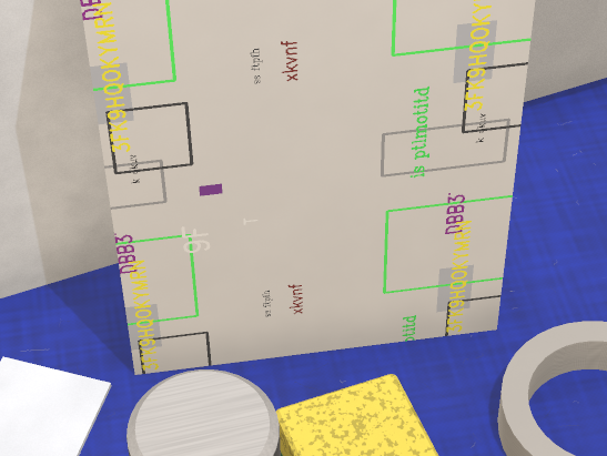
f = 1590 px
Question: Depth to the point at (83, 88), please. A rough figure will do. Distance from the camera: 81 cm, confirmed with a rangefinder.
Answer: The camera is 81 cm from the point at (83, 88).

